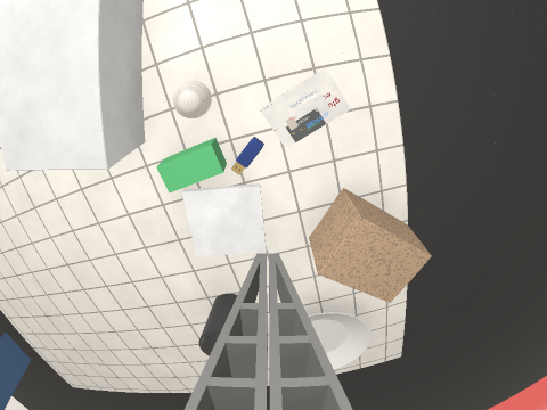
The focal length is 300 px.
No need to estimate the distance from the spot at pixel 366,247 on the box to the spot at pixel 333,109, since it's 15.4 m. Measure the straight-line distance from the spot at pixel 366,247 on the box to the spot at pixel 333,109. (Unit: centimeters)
That 15.4 m doesn't fit this picture. I'd estimate 15.4 cm.
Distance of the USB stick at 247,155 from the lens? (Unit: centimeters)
32.5 cm
